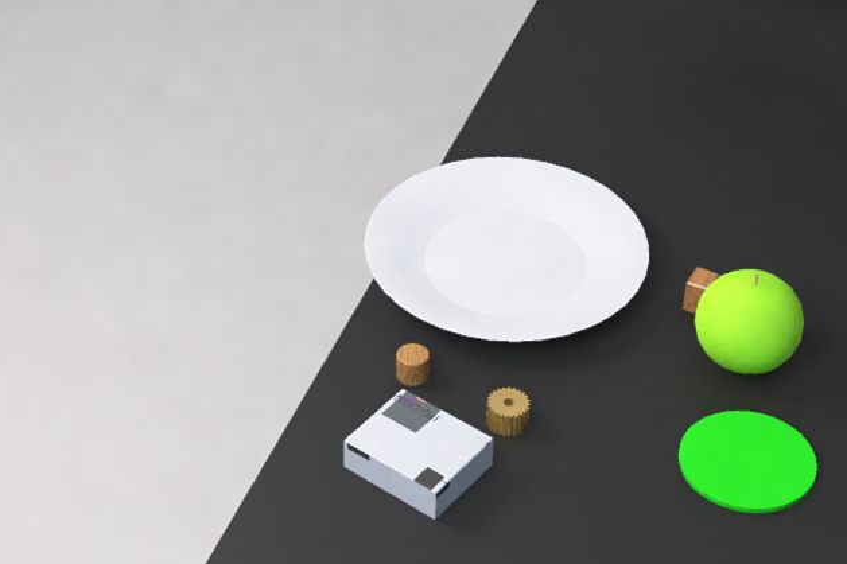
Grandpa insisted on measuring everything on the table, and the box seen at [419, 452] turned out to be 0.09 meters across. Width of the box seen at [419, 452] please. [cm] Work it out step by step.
Actual span = 9.0 cm (from the question)
There's nothing to calculate: the width is 9.0 cm.
